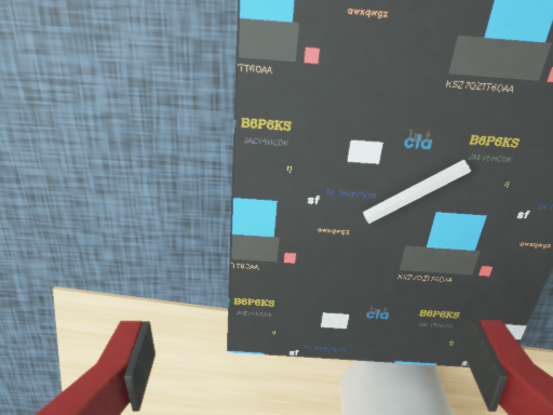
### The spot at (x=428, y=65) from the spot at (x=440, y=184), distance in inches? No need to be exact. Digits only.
2

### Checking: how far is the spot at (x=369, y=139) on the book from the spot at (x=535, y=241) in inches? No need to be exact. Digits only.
4

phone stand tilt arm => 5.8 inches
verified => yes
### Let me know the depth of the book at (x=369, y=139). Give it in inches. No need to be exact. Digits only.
8

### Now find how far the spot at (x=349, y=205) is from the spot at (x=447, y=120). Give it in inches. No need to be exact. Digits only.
2

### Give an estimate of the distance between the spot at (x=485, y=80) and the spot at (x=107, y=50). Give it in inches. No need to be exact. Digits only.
6

